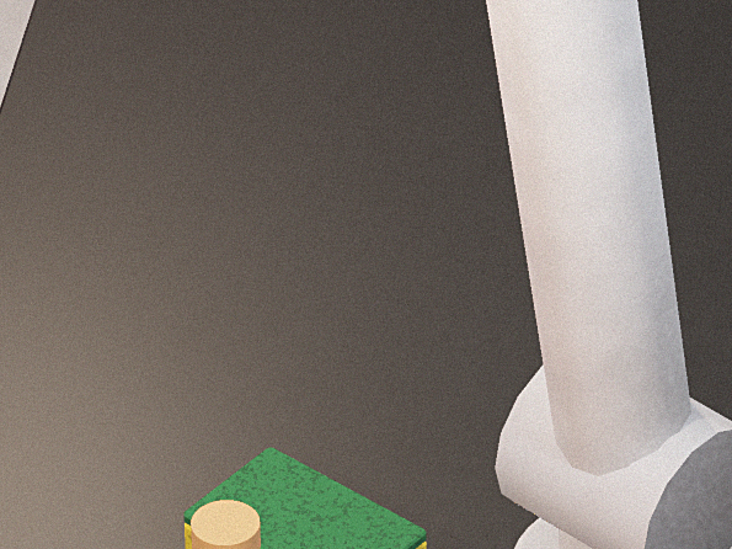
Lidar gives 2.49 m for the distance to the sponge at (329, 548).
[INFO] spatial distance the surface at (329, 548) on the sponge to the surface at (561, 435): 0.13 m
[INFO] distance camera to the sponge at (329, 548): 2.49 m
